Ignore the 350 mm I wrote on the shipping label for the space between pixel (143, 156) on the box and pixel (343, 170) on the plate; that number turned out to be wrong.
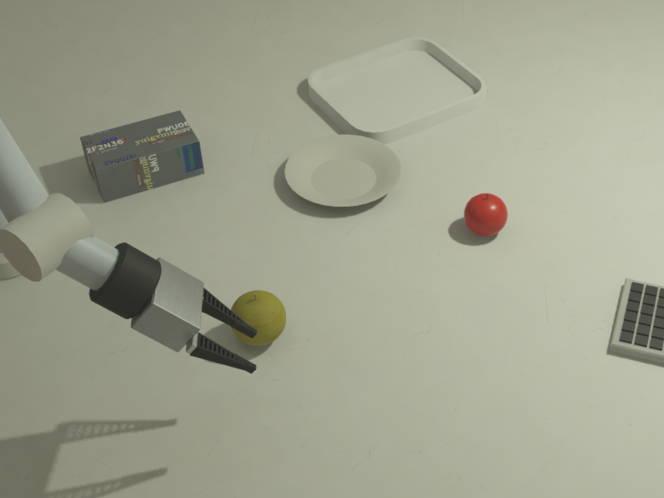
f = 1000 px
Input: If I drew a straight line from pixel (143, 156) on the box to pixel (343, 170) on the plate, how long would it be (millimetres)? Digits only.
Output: 301
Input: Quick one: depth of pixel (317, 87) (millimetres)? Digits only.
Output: 1730
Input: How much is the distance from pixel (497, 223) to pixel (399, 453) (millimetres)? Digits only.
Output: 397
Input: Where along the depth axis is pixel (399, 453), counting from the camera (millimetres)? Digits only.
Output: 1164
